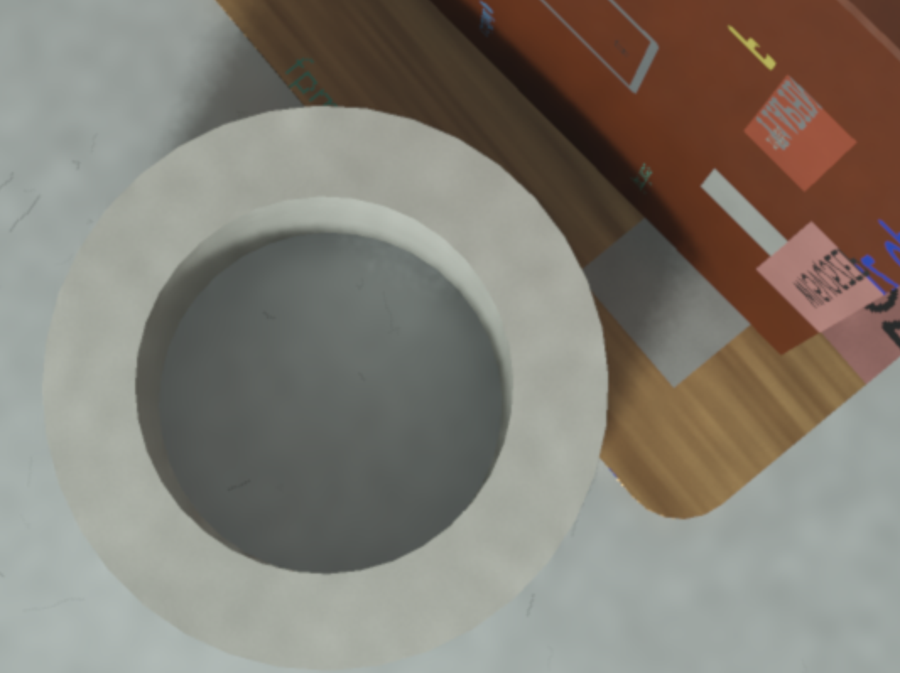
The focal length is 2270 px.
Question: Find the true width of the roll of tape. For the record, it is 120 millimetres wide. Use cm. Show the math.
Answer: Physical span = 12.0 cm (as stated)
There's nothing to calculate: the width is 12.0 cm.
